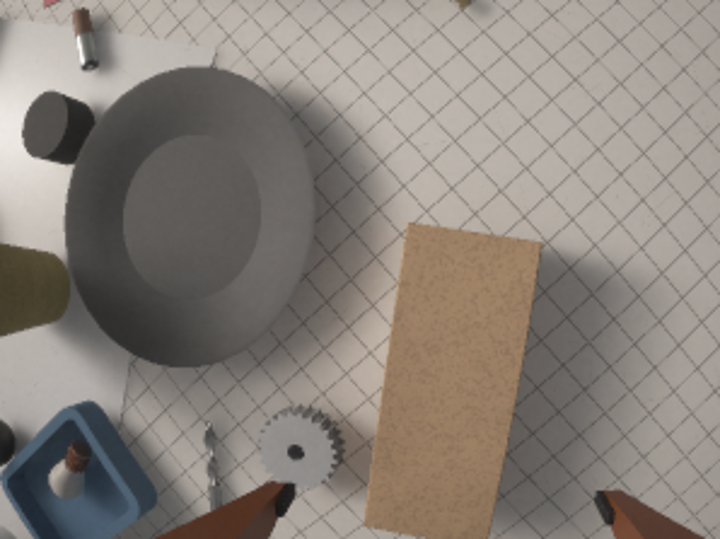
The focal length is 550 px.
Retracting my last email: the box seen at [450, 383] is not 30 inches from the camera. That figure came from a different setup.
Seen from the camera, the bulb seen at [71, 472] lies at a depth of 13 inches.
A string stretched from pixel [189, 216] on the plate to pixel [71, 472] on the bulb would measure 7.8 inches.
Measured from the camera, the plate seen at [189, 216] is 12.8 inches away.
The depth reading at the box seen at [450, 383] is 10.1 inches.
